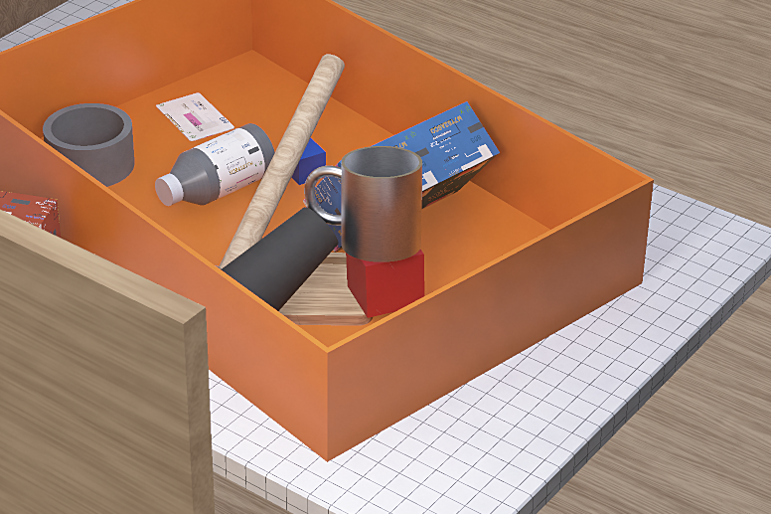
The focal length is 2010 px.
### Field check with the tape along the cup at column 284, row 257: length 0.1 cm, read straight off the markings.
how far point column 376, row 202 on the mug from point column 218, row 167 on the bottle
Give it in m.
about 0.27 m

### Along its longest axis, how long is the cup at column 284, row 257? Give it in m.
Roughly 0.1 m. The 0.1 cm figure must have the wrong number or unit.

